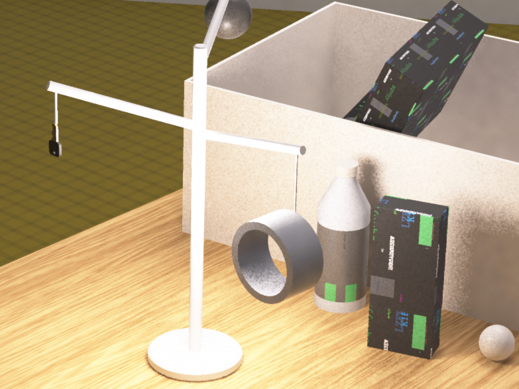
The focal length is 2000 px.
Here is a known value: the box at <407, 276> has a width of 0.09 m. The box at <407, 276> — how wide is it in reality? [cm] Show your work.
True size = 9.0 cm (your figure)
No estimate is needed, so the answer is 9.0 cm.
